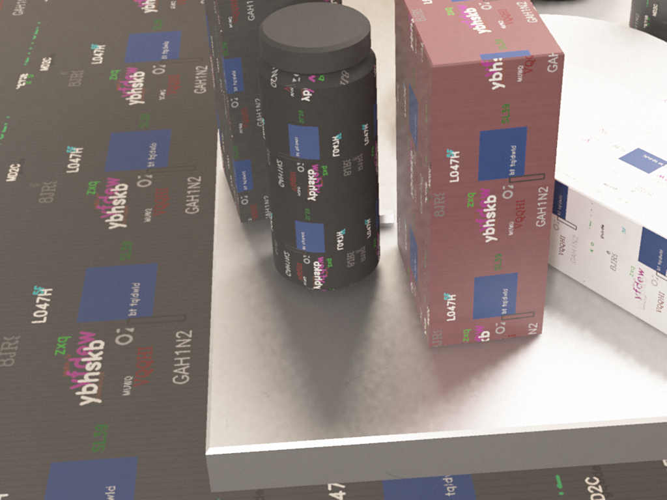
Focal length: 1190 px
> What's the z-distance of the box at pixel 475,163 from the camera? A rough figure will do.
about 55 cm
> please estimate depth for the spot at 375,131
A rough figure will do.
about 61 cm
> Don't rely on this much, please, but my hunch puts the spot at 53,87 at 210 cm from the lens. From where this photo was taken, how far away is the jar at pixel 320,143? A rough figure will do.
about 59 cm
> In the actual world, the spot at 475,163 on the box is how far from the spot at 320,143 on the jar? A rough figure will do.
about 9 cm
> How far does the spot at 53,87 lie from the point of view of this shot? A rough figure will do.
about 218 cm
